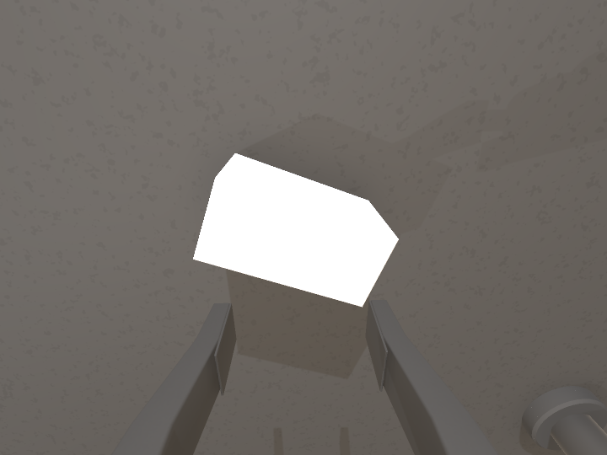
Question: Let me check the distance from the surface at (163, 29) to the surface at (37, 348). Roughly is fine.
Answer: 0.31 meters

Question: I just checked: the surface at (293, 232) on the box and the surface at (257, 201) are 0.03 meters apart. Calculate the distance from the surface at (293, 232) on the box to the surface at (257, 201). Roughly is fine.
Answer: 0.03 meters

